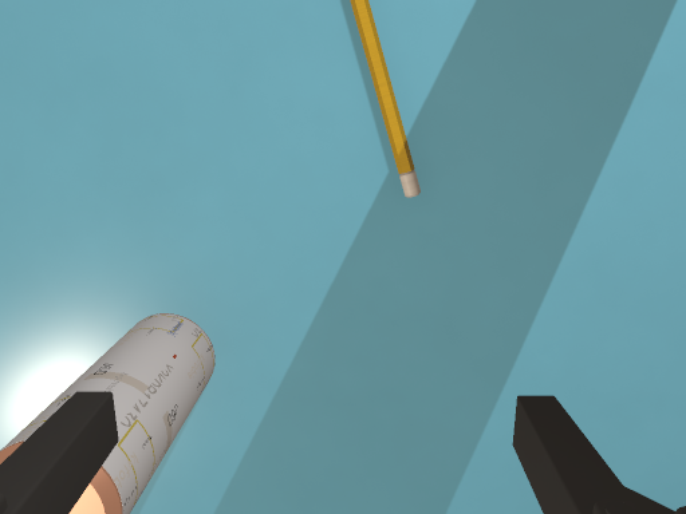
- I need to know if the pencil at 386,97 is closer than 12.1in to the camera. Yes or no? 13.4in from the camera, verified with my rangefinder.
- No
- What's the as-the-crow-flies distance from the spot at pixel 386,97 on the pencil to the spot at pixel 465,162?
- Around 2.5in
